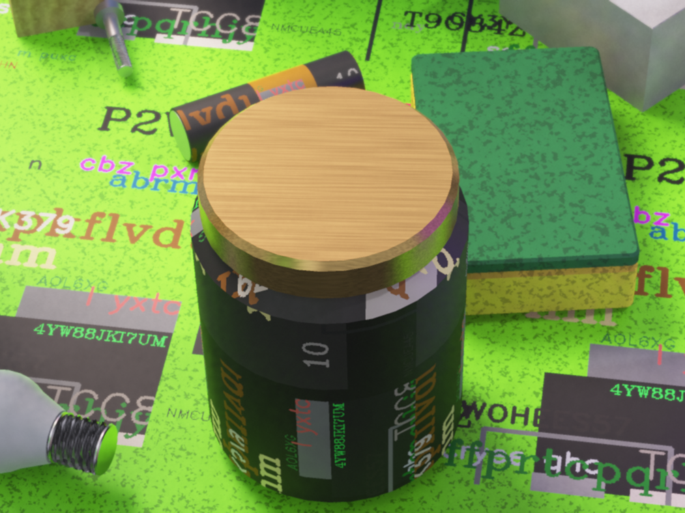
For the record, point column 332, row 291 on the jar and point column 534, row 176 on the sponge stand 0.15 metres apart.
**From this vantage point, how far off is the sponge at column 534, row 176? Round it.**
0.68 metres

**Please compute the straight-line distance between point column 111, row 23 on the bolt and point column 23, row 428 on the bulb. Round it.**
0.21 metres

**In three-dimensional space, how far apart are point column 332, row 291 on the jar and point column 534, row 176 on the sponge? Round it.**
0.15 metres

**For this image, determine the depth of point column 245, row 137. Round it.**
0.58 metres

